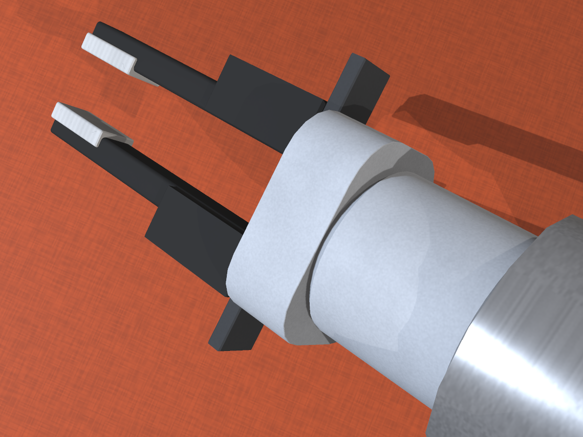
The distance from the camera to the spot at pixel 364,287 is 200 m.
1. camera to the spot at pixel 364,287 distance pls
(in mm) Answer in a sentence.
It looks closer to 200 mm, so I'd double-check that 200 m.
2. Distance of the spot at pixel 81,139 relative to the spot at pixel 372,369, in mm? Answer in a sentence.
They're about 222 mm apart.
